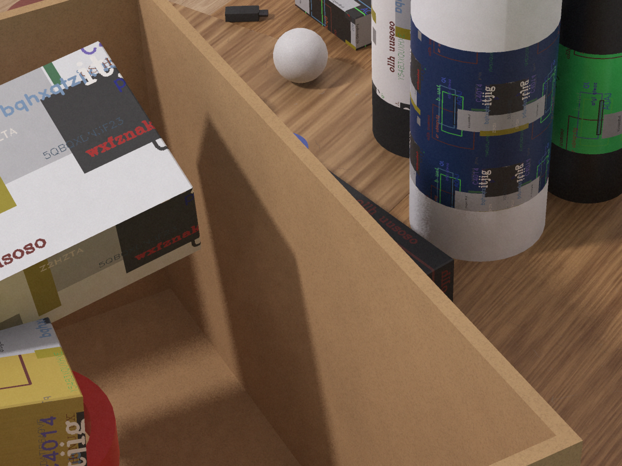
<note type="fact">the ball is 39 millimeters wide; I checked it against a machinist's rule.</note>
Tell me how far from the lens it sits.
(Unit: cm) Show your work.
Real size = 3.9 cm (from the question)
Edge pixels: (281, 36), (319, 74)
Size in pixels = √((319 - 281)² + (74 - 36)²) = 54 px
Focal length ≈ 1600 px
Depth = focal length · real size / size in pixels = 1600 · 3.9 / 54 = 115.6 cm
